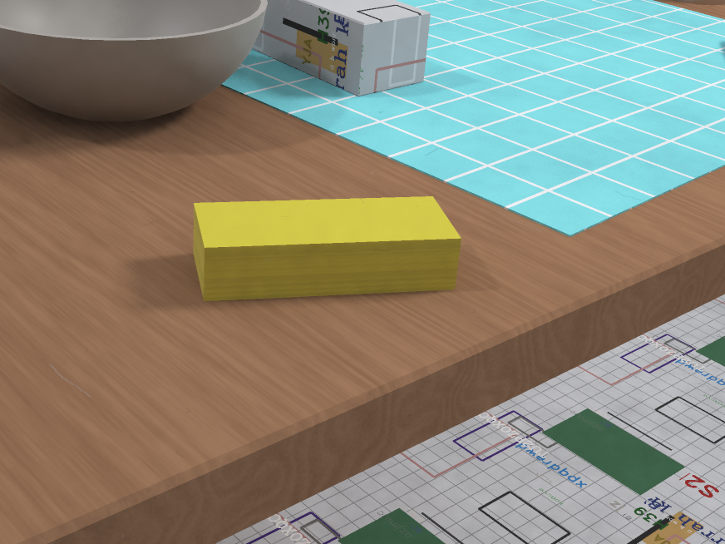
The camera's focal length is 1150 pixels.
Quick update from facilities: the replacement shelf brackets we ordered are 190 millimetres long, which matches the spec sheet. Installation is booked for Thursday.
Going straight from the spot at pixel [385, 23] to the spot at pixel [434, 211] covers 178 millimetres.
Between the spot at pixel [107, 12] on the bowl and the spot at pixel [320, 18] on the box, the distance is 107 millimetres.
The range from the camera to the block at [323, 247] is 371 millimetres.
